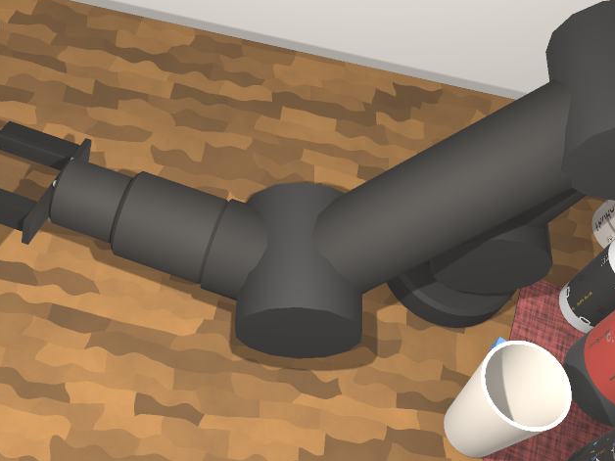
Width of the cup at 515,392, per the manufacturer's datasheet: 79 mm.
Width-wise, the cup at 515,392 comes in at 79 mm.
